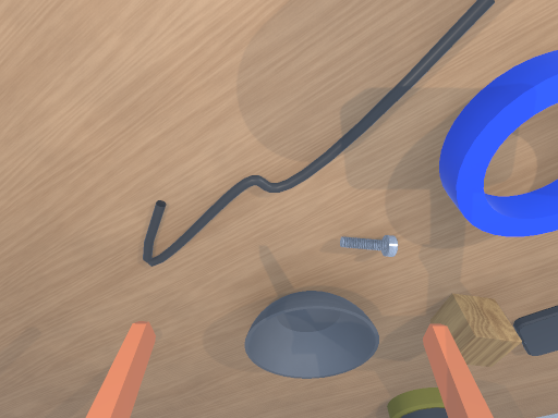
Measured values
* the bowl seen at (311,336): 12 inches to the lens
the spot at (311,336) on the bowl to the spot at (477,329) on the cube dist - 5 inches
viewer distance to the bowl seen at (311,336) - 12 inches
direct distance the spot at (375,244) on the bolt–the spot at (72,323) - 11 inches
